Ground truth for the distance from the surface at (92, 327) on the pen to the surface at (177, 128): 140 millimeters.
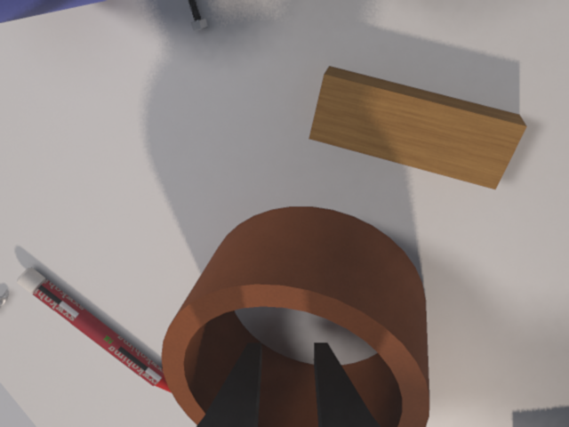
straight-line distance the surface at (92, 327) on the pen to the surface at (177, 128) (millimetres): 140
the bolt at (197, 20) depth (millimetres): 176
